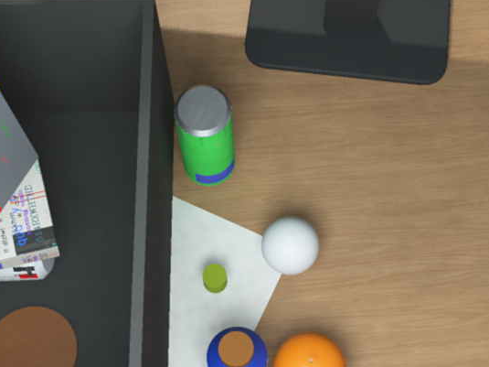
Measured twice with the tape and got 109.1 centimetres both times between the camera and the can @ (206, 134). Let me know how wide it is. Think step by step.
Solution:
Depth ~ 109.1 cm (given)
Edges: (179, 140), (232, 130)
Size in the image = sqrt((232 - 179)**2 + (140 - 130)**2) = 54 px
Focal length ~ 1010 px
Real size = depth * size in the image / focal length = 109.1 * 54 / 1010 = 5.8 cm
